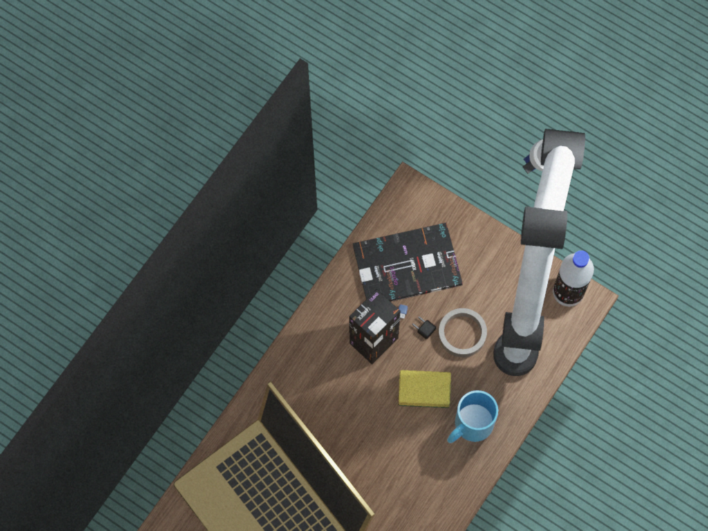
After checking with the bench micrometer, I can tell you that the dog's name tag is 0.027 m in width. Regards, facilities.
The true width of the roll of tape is 0.1 m.
